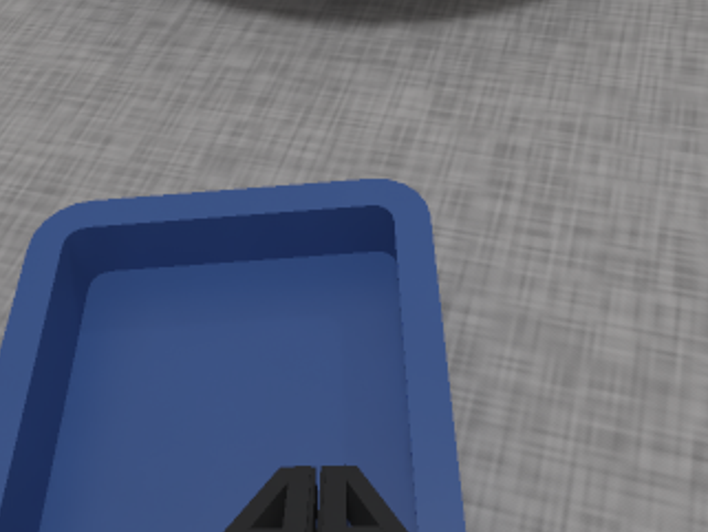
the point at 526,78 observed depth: 196 millimetres
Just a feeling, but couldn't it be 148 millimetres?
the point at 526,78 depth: 196 millimetres
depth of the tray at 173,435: 145 millimetres
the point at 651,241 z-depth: 165 millimetres
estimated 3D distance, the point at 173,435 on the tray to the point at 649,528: 81 millimetres
